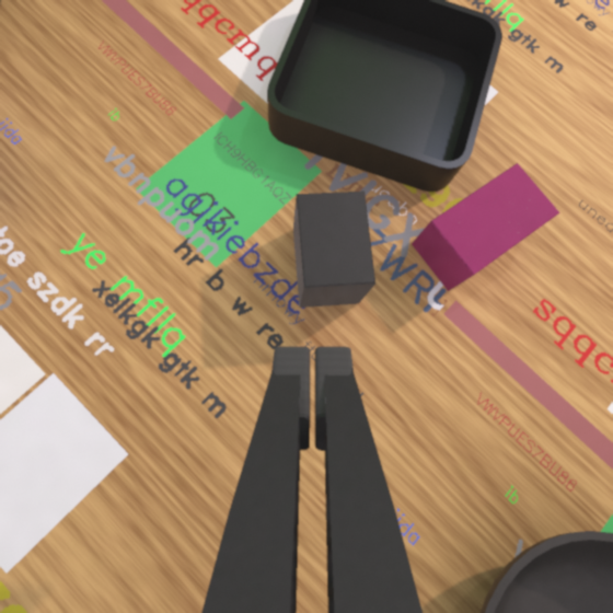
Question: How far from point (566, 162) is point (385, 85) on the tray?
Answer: 4.1 inches.

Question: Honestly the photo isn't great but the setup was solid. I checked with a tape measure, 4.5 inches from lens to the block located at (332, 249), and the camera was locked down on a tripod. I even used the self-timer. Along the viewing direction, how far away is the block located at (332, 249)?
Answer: 4.5 inches.

